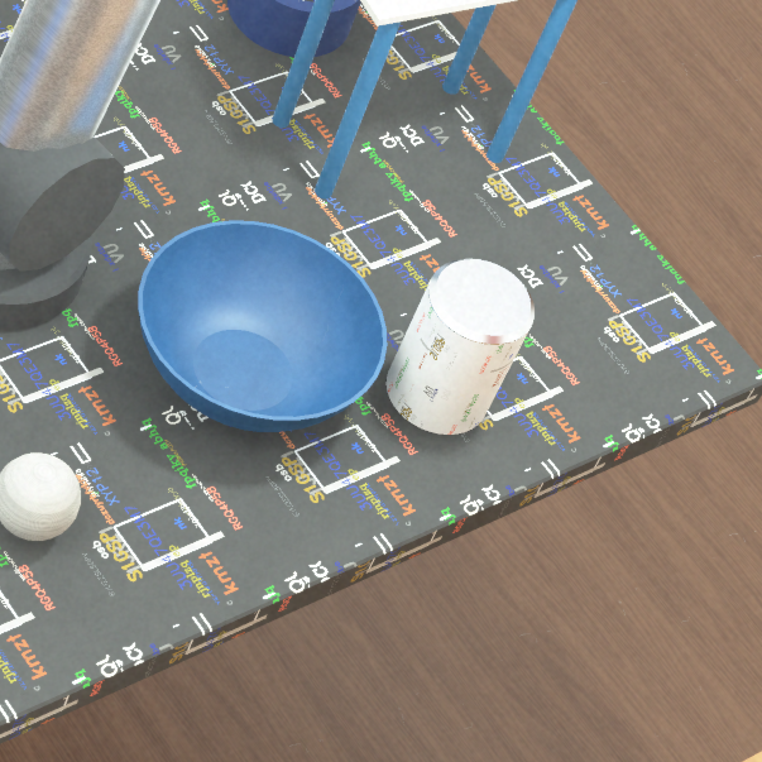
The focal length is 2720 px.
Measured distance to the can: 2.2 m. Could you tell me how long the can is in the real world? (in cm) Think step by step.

Distance = 220.0 cm, as given
Opposite edges: (418, 427), (499, 266)
Span in the image = √((499 − 418)² + (427 − 266)²) = 180 px
Real span = distance × span in the image ÷ focal length = 220.0 × 180 ÷ 2720 = 14.6 cm
